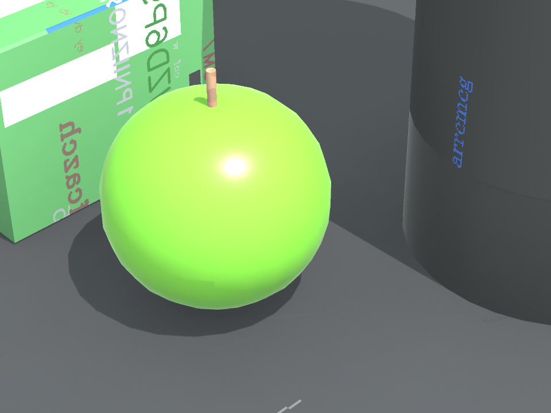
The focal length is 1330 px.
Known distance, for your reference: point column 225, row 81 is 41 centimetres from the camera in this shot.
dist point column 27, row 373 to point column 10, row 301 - 3 centimetres
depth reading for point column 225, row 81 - 41 centimetres
